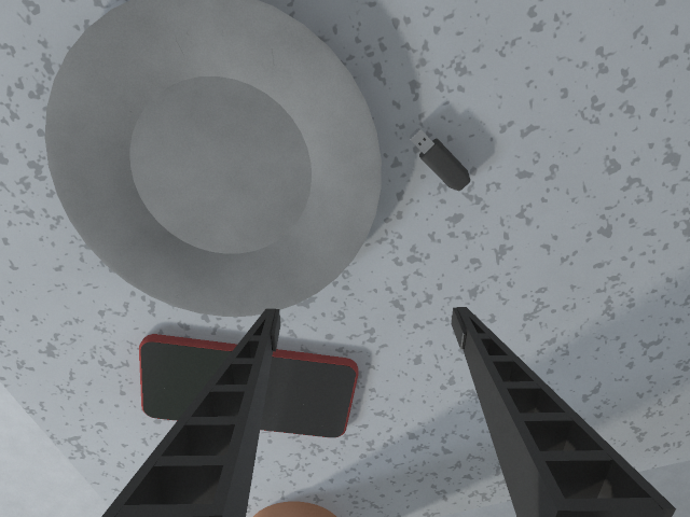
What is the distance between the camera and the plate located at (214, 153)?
26.3cm
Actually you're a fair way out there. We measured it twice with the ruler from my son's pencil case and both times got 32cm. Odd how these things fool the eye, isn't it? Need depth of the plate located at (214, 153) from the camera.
32cm
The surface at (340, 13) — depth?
28.7cm
